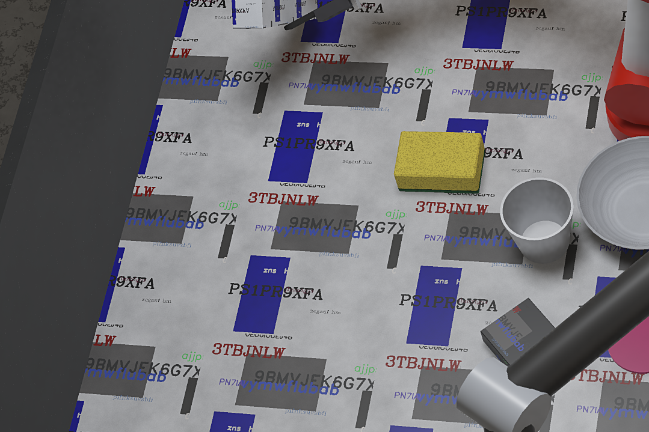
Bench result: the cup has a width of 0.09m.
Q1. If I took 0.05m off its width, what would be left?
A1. 0.04m

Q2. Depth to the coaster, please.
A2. about 2.64m

